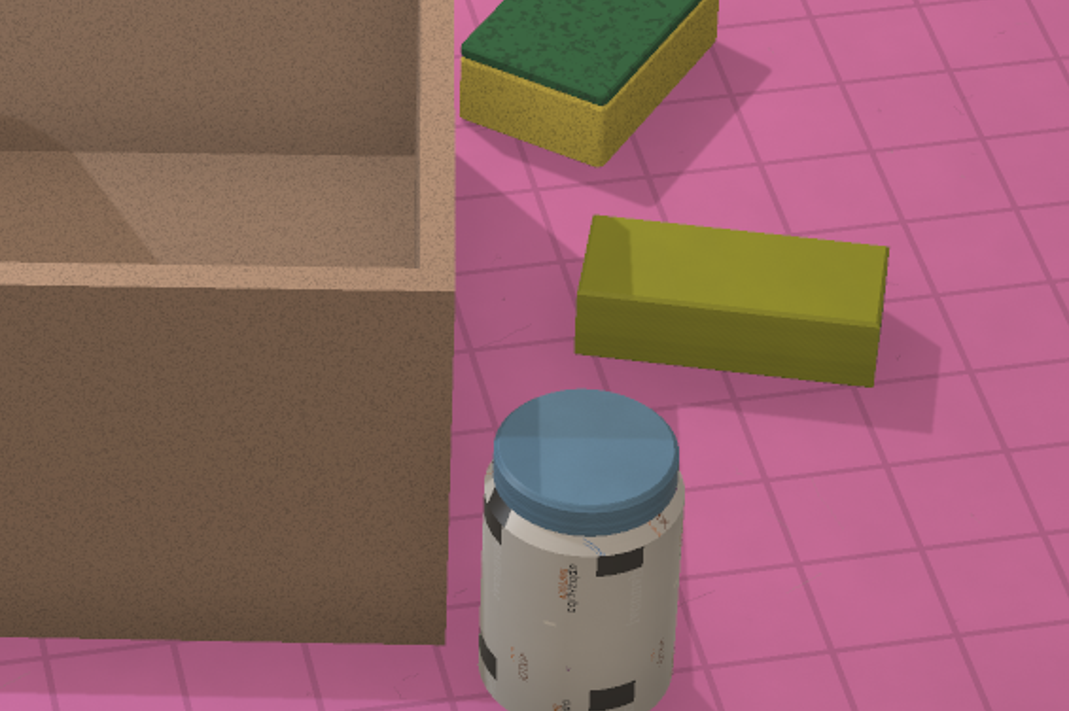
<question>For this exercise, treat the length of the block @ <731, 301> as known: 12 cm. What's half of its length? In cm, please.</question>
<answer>6 cm.</answer>
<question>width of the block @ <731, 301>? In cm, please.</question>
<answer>About 6 cm.</answer>
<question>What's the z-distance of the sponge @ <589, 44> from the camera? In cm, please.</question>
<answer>About 201 cm.</answer>
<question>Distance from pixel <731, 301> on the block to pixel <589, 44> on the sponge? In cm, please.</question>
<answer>About 17 cm.</answer>
